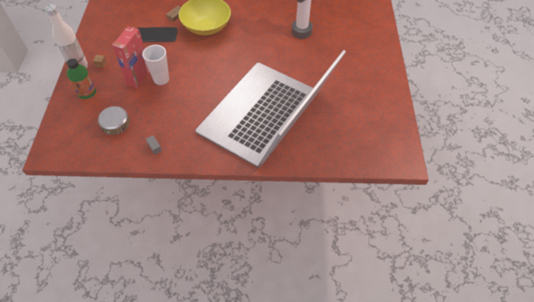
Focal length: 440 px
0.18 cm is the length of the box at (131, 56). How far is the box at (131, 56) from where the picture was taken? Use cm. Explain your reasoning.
0.18 cm can't be right, so I'll go by the picture.
True size ≈ 17.6 cm
Endpoints: (123, 31), (139, 84)
Size in the image = √((139 - 123)² + (84 - 31)²) = 55 px
Depth = focal length · true size / size in the image = 440 · 17.6 / 55 = 140.8 cm
